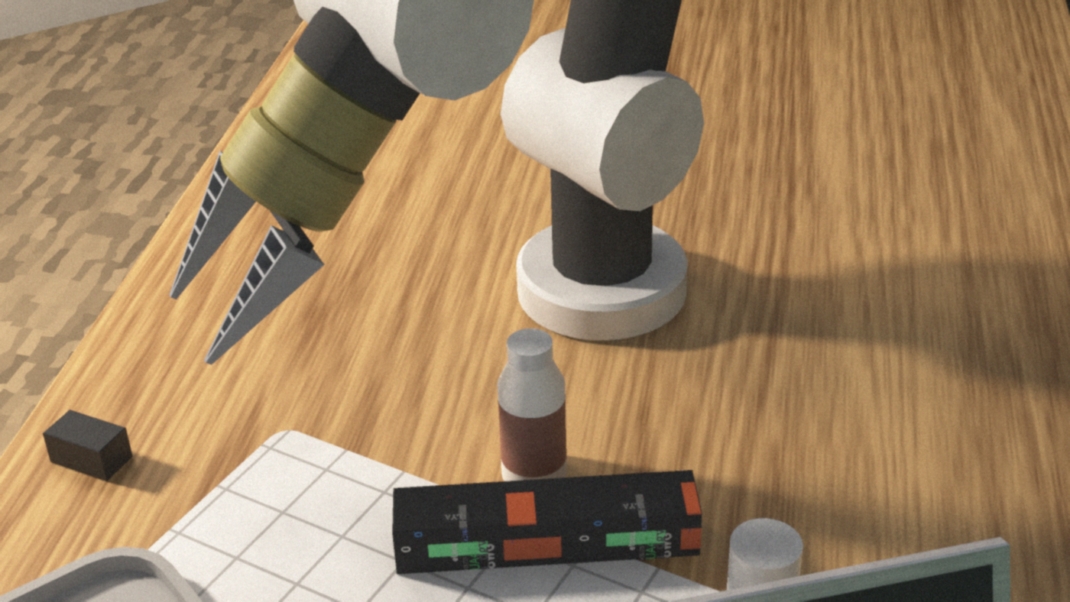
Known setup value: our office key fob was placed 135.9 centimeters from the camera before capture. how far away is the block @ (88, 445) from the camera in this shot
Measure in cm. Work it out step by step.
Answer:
Real span ≈ 6.1 cm
Edge pixels: (45, 430), (129, 458)
Span in pixels = √((129 − 45)² + (458 − 430)²) = 89 px
Focal length ≈ 1520 px
Distance = focal length × real span / span in pixels = 1520 × 6.1 / 89 = 104.2 cm
